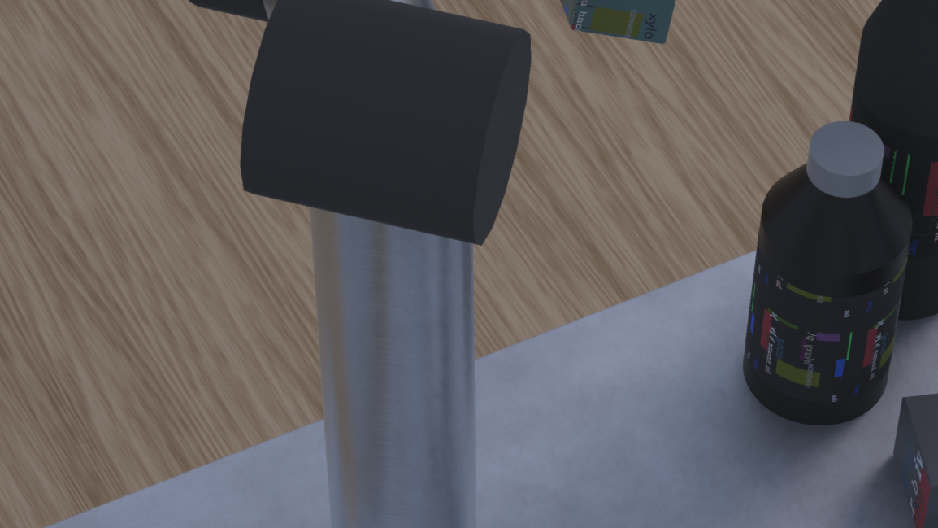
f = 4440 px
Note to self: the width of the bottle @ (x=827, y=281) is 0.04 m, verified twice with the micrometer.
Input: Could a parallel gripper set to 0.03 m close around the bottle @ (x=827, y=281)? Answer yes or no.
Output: no
